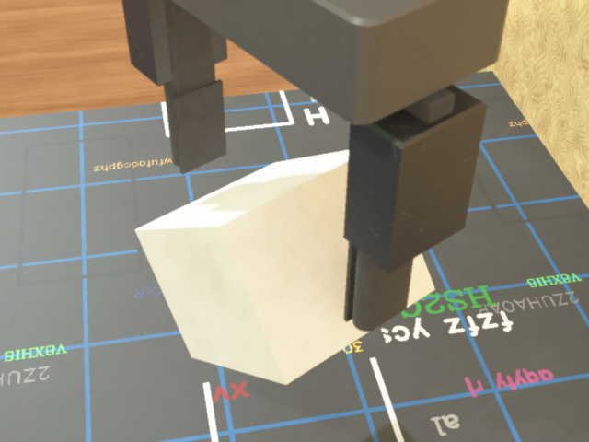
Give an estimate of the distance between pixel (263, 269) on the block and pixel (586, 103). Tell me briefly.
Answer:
Estimated: 25.9 centimeters.
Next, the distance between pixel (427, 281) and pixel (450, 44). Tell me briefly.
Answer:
About 11.9 centimeters, straight-line.
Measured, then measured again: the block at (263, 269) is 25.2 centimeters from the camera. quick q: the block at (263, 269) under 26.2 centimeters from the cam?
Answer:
Yep.
